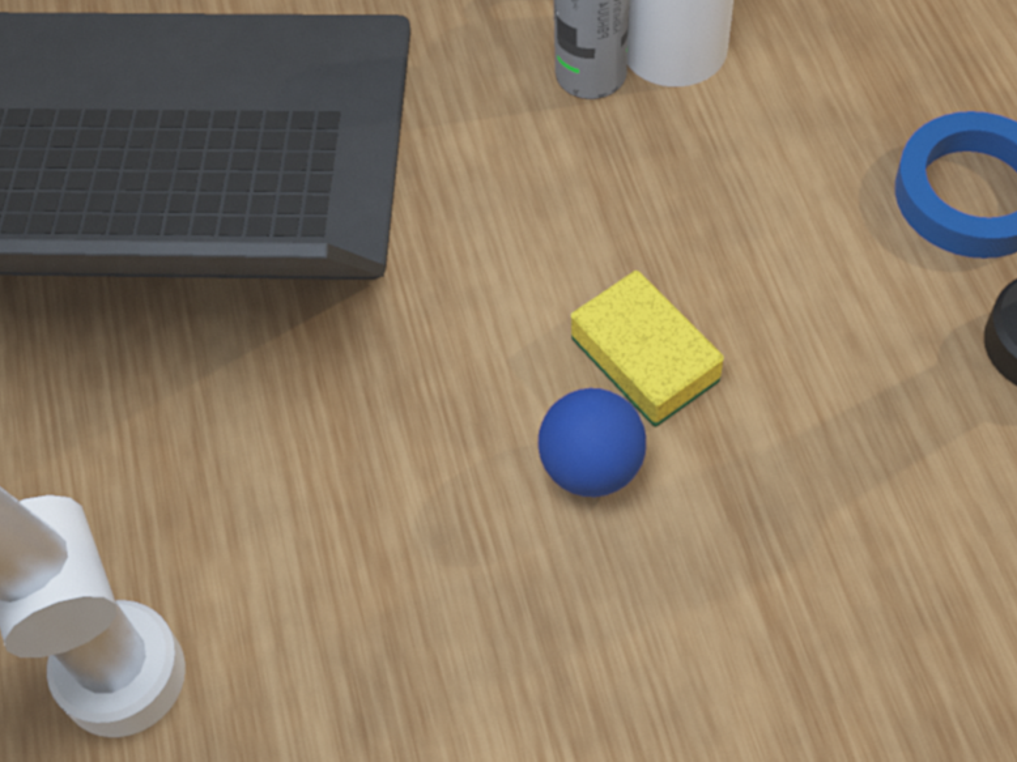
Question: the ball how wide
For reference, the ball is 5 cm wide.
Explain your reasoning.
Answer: True size ≈ 5.0 cm, as given
No estimate is needed, so the answer is 5.0 cm.
